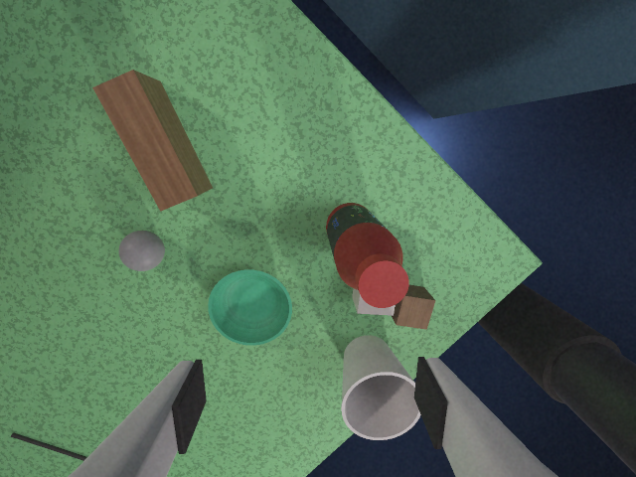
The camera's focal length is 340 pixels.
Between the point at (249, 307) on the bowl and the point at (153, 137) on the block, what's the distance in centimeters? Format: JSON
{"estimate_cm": 18.4}

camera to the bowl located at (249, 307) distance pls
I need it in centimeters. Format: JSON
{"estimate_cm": 35.1}

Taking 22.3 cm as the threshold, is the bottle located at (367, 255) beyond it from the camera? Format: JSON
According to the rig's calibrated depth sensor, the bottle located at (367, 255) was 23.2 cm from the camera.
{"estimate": true}

